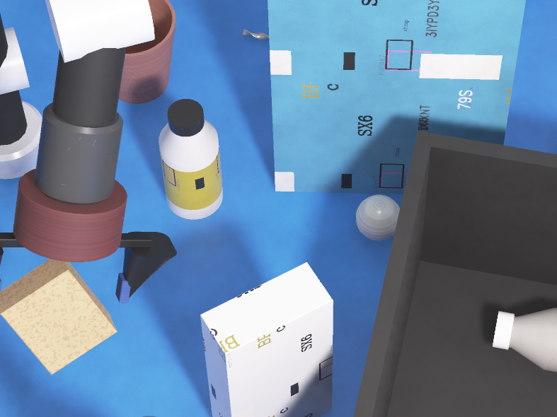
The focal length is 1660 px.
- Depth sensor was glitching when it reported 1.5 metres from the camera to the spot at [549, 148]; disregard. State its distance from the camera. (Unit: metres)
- ~1.493 metres.
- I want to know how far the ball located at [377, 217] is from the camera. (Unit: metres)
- ~1.411 metres.
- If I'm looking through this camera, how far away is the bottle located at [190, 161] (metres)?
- ~1.387 metres.
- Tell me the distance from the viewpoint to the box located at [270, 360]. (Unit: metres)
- ~1.223 metres.
